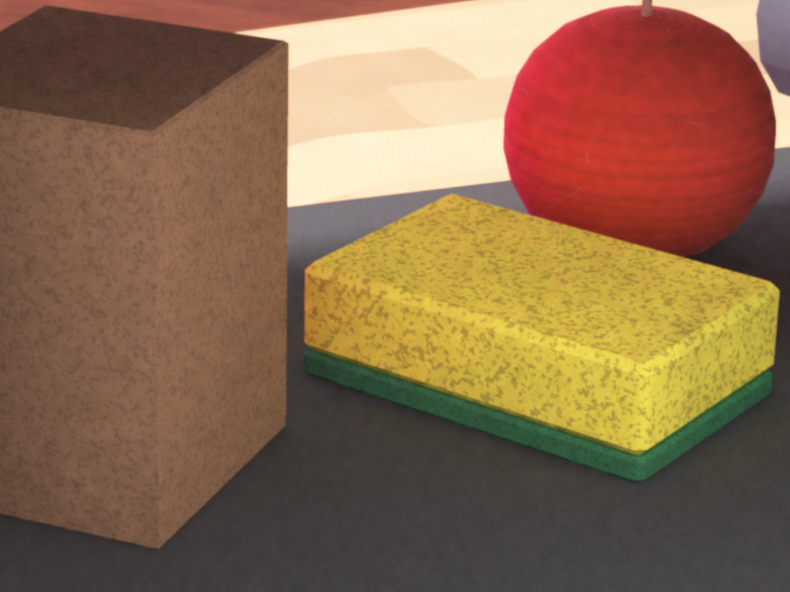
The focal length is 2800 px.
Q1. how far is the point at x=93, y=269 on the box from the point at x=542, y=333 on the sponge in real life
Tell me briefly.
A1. It comes to 10.6 cm.

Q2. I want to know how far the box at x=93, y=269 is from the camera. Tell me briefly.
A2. Looks like 54.1 cm.

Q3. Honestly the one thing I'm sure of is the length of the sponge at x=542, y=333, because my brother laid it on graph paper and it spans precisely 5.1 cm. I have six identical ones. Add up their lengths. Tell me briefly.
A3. That would be 30.6 cm.

